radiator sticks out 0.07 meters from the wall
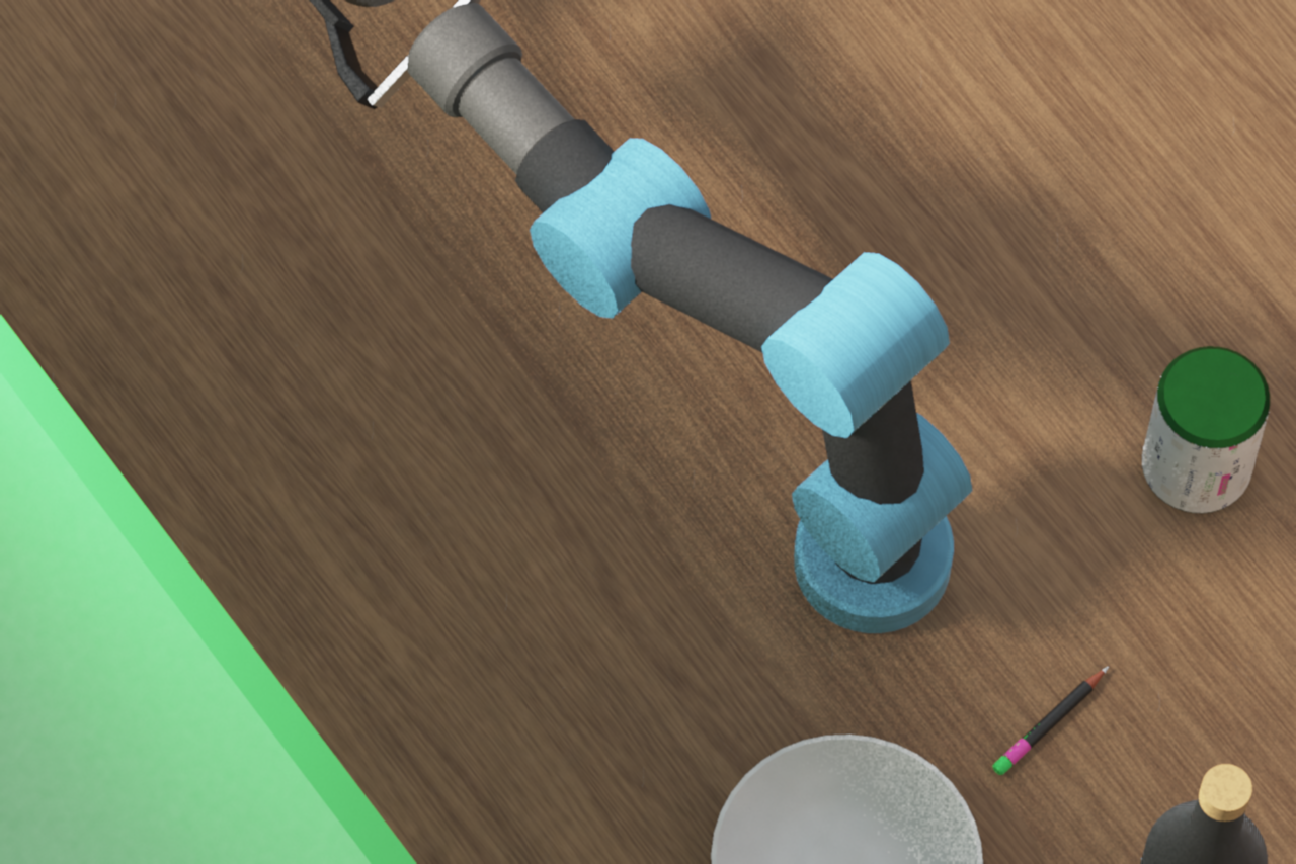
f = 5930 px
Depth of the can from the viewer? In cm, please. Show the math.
Actual size ≈ 7.2 cm
Edge pixels: (1151, 416), (1259, 443)
Size in the image = √((1259 - 1151)² + (443 - 416)²) = 111 px
Distance = focal length × actual size / size in the image = 5930 × 7.2 / 111 = 384.6 cm
